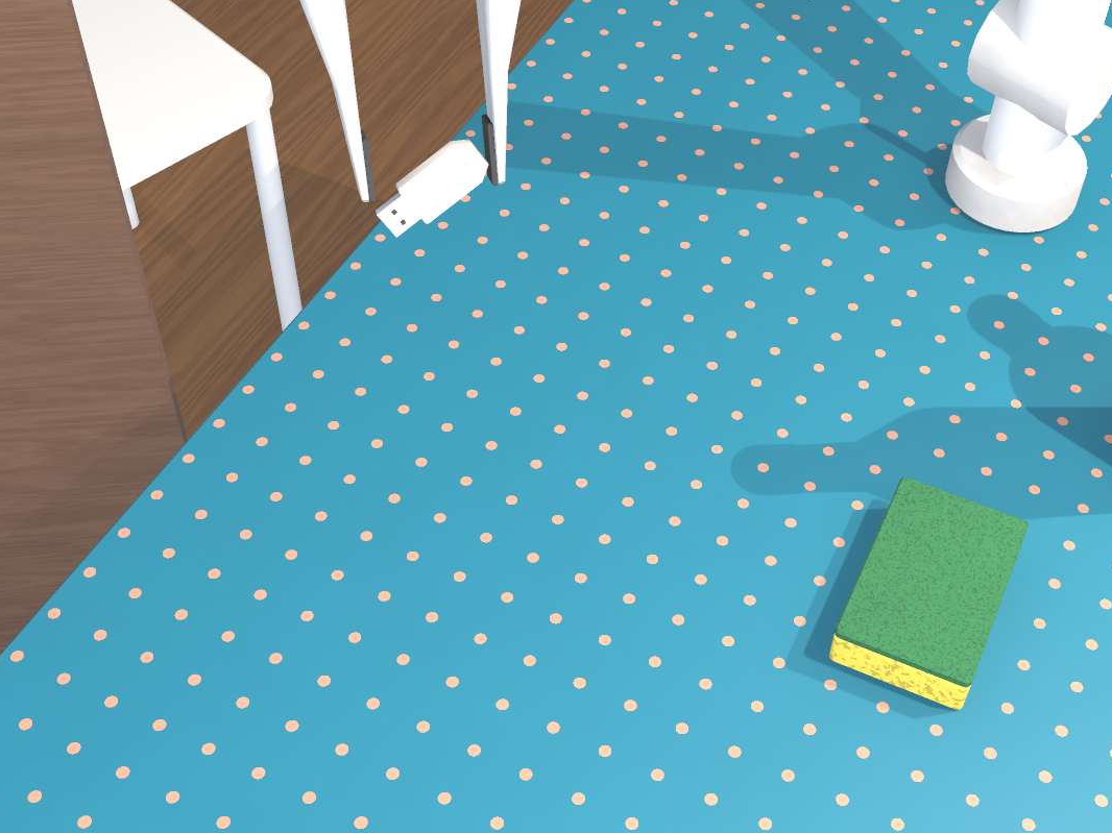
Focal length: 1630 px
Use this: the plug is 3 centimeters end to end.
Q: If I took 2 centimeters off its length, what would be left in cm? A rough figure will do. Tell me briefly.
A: Going by the figure you gave, it's 1 centimeter.
